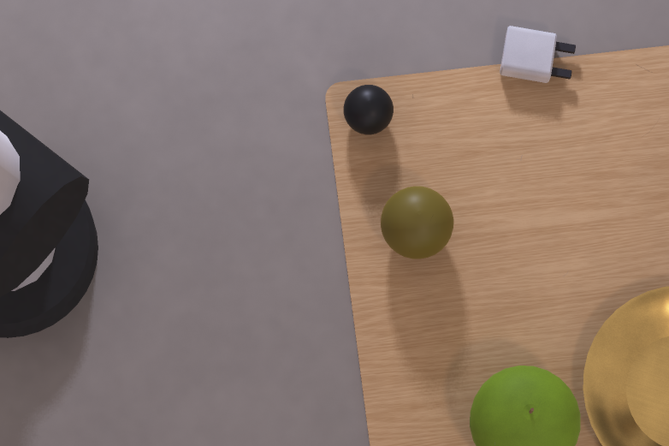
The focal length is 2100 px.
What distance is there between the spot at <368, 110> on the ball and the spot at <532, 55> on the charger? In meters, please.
0.14 m
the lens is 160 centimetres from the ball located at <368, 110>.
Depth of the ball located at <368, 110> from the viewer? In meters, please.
1.6 m
